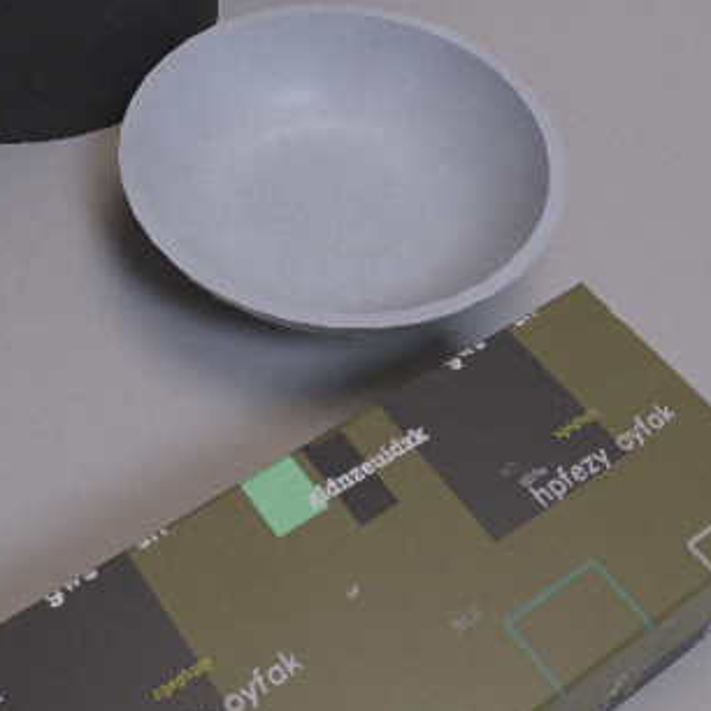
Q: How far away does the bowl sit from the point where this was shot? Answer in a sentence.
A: The depth of the bowl is 259 mm.
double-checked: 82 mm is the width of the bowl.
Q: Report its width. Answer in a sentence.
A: The width across the bowl works out to 82 mm.
